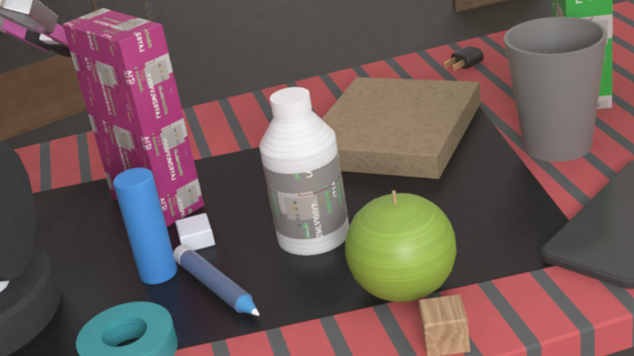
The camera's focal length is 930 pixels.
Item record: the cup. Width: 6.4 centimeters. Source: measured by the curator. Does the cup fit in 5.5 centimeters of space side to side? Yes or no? No
